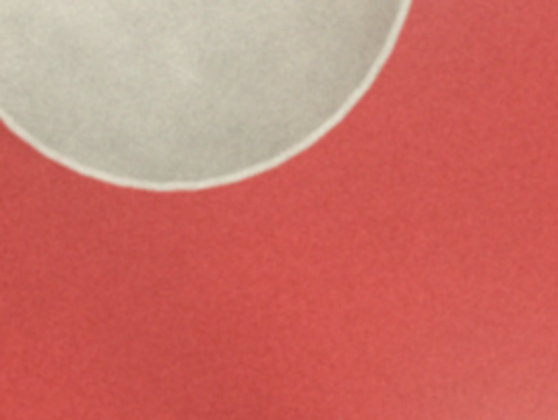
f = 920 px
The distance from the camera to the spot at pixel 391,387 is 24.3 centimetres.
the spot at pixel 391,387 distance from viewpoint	24.3 centimetres
